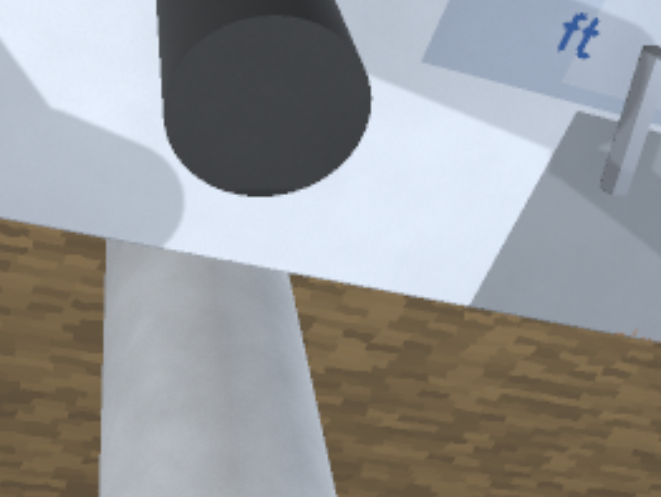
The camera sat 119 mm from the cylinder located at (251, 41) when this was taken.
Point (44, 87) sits 183 mm from the camera.
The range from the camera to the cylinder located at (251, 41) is 119 mm.
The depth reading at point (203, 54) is 119 mm.
